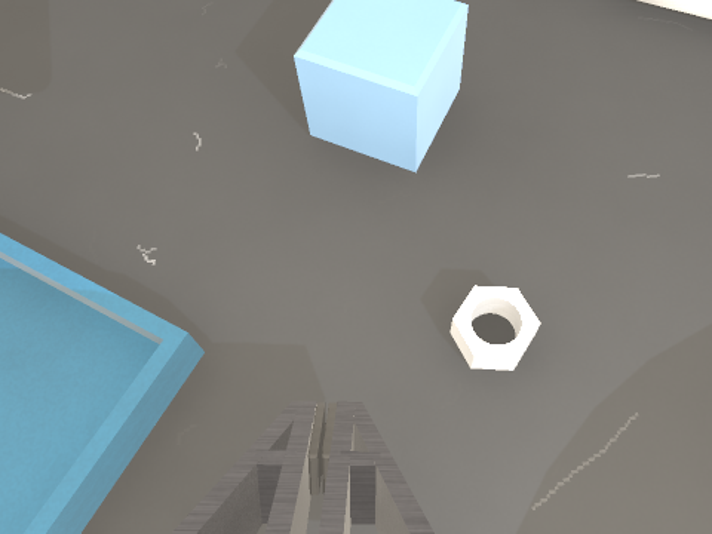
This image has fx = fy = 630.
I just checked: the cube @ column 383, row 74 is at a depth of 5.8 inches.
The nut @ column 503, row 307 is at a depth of 5.8 inches.
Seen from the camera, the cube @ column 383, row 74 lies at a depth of 5.8 inches.
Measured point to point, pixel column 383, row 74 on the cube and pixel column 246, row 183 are 2 inches apart.
